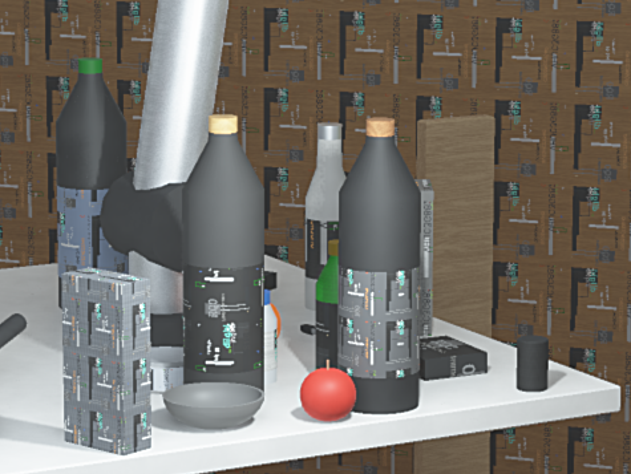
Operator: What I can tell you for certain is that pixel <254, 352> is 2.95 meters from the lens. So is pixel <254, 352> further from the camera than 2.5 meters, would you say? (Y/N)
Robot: Y
